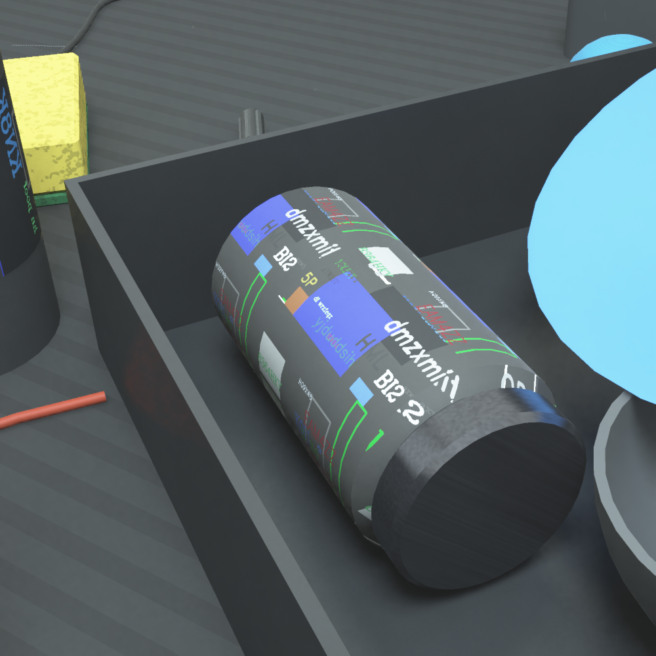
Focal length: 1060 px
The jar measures 65 millimetres across.
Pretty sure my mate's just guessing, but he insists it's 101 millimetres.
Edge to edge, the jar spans 65 millimetres.
